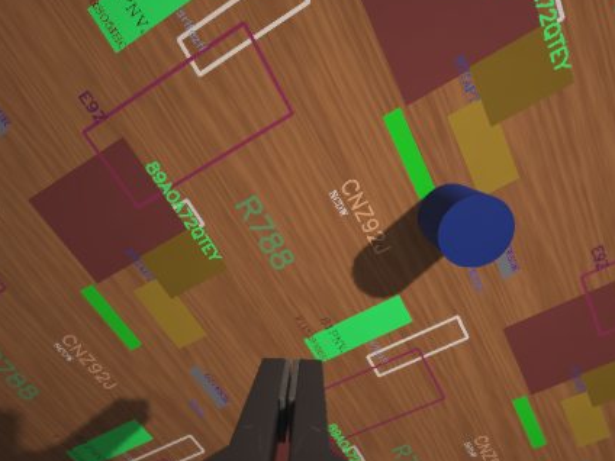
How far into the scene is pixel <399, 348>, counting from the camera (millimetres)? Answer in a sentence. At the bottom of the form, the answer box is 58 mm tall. Pixel <399, 348> is at a depth of 216 mm.
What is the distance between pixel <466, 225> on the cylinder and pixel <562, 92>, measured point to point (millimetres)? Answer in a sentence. The straight-line distance between pixel <466, 225> on the cylinder and pixel <562, 92> is 87 mm.
